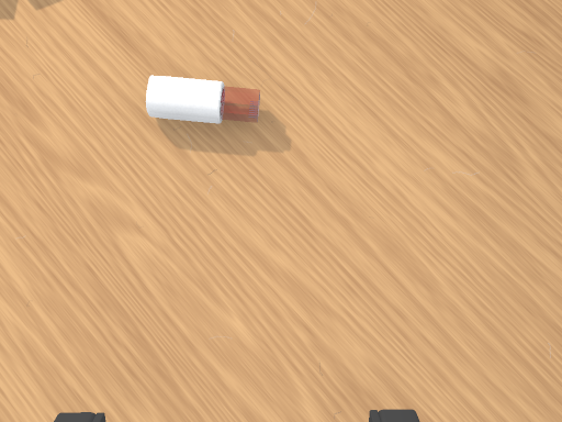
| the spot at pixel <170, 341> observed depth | 16.9 cm |
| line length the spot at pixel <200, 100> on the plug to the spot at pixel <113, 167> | 4.5 cm |
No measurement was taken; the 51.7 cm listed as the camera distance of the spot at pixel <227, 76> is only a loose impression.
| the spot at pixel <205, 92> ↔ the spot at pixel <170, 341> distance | 9.6 cm |
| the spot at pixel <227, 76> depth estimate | 19.7 cm |
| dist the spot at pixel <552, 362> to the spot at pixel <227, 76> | 17.4 cm |
